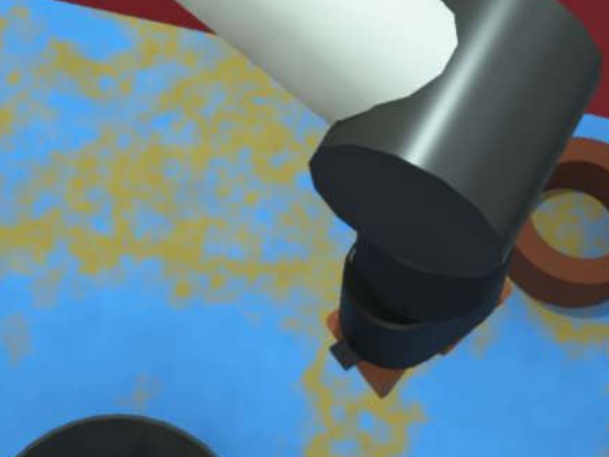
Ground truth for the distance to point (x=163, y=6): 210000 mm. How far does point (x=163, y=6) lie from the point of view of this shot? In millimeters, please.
About 2394 mm, going by the photo. Is 210000 mm a typo?
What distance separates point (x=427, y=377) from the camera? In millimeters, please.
Point (x=427, y=377) sits about 1234 mm away.
